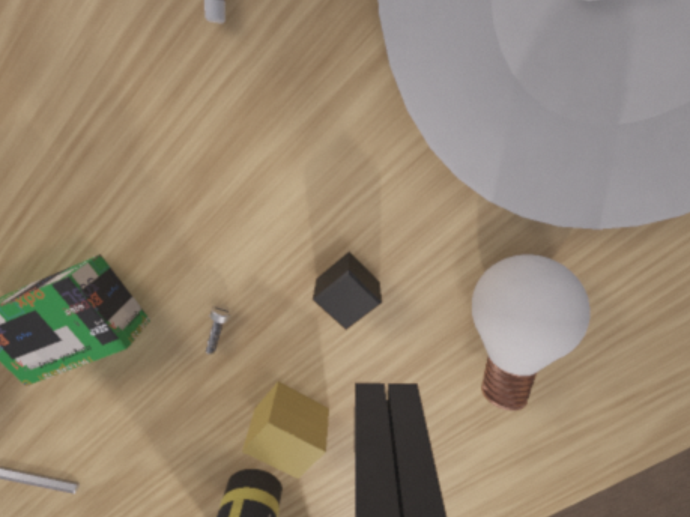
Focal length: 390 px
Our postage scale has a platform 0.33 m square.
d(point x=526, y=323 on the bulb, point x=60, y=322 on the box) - 0.23 m
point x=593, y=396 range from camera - 0.254 m
